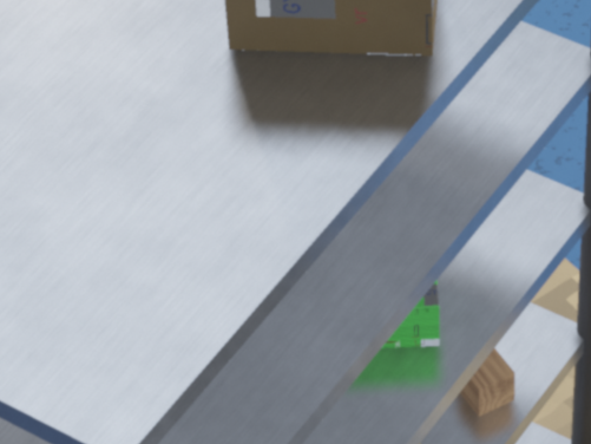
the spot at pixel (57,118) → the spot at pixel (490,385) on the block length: 0.5 metres
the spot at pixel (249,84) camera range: 1.5 metres
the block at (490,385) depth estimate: 1.8 metres
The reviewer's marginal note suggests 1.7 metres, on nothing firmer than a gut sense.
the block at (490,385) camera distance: 1.8 metres
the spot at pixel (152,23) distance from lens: 1.5 metres
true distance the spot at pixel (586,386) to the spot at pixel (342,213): 0.5 metres
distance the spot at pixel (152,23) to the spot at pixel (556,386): 0.5 metres
